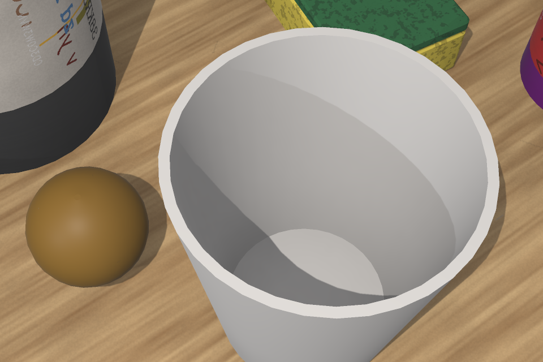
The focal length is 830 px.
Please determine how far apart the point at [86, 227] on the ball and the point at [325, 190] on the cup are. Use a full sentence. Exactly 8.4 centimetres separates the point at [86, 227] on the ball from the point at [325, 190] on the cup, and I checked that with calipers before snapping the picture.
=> The straight-line distance between the point at [86, 227] on the ball and the point at [325, 190] on the cup is 8.4 centimetres.
